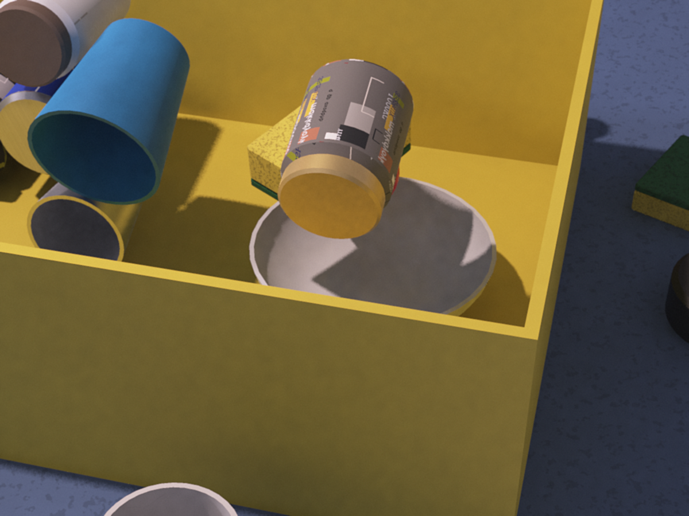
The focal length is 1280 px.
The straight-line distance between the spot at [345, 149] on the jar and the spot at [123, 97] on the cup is 16.7 cm.
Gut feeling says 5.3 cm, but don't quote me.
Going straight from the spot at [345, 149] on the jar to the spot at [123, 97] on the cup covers 16.7 cm.
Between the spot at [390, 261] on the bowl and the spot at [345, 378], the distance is 26.4 cm.
